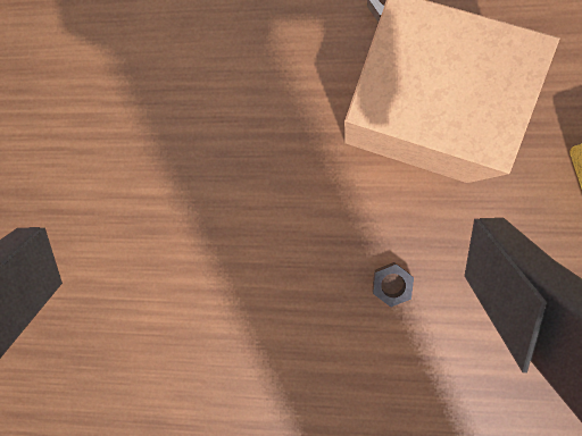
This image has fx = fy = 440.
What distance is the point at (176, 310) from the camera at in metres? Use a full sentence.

The camera sees the point at (176, 310) at a depth of 0.251 metres.

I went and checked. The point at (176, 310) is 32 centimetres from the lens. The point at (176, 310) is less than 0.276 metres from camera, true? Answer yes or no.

No.

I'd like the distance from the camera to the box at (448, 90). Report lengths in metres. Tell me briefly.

The camera depth at the box at (448, 90) is 0.217 metres.

